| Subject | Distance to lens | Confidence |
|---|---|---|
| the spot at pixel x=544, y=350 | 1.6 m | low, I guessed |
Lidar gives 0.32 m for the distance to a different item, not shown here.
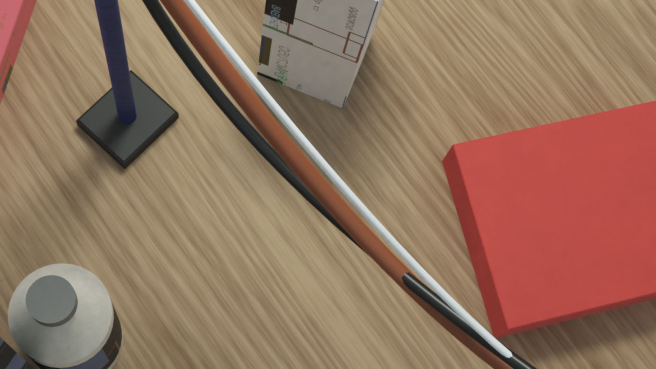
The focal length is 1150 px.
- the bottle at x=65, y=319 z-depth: 0.7 m.
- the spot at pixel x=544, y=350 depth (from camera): 0.89 m.
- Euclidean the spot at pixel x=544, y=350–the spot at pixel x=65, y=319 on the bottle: 0.38 m.
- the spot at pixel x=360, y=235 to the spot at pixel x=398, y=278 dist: 0.03 m.
